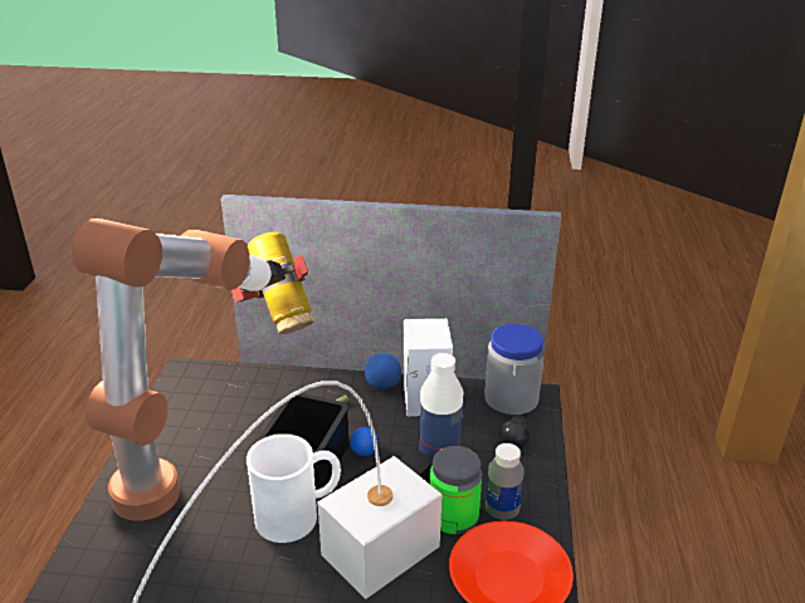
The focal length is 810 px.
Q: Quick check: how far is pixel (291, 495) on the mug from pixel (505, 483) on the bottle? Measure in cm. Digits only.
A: 26
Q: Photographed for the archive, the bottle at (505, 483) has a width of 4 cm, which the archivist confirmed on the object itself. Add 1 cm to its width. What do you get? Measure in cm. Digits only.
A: 5
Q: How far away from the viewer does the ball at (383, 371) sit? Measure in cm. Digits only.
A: 117.1
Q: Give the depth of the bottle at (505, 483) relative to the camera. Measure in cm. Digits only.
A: 95.7
